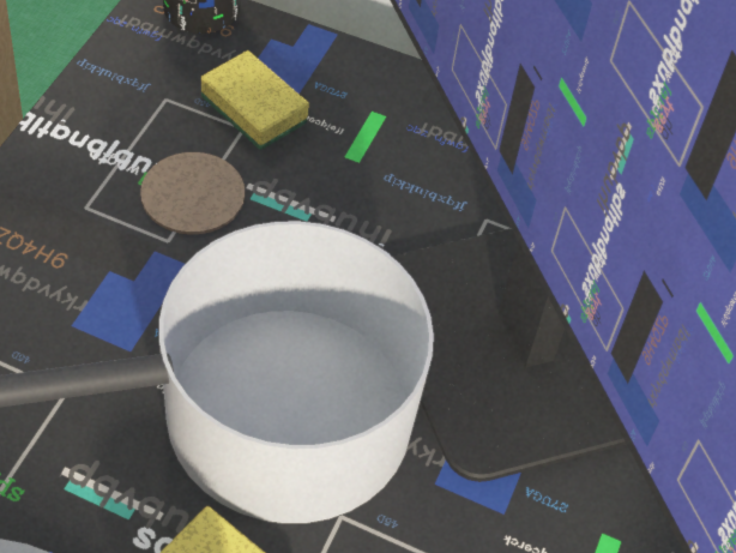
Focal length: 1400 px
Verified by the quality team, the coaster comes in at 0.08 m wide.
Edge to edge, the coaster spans 0.08 m.
